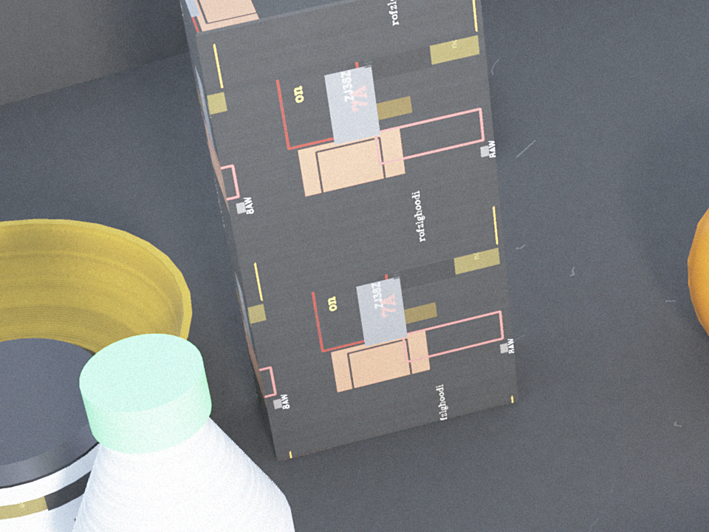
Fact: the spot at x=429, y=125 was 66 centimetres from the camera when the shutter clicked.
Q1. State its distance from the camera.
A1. 66 centimetres.

